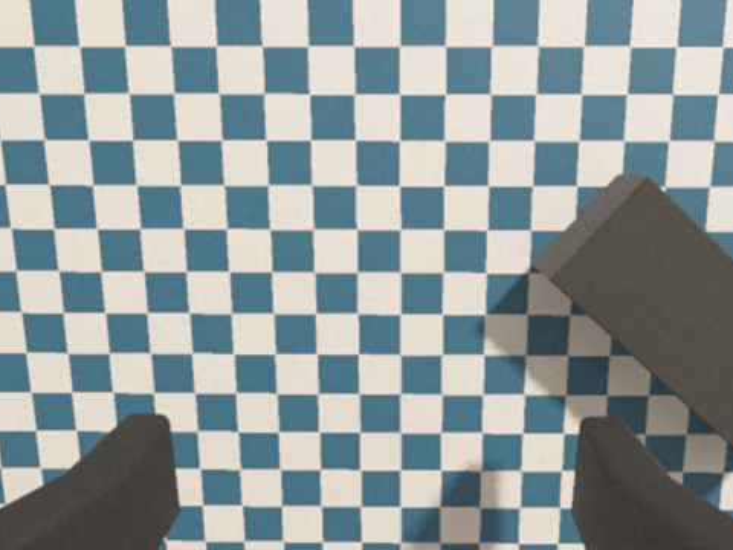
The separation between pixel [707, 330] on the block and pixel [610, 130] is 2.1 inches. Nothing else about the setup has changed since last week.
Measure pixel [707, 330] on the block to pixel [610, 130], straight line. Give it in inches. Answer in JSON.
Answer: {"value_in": 2.1}
